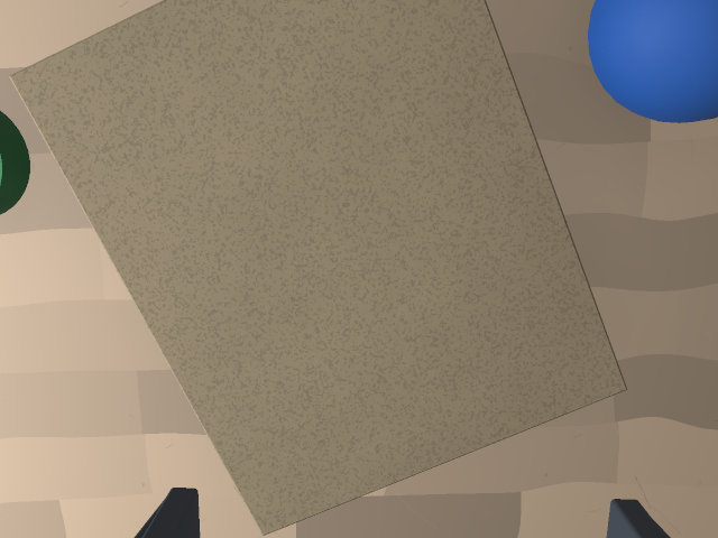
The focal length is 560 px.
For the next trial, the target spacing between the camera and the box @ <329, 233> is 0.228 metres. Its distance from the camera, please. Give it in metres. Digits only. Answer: 0.192
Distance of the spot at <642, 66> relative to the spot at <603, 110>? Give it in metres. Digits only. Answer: 0.051
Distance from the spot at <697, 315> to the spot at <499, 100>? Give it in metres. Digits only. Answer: 0.145
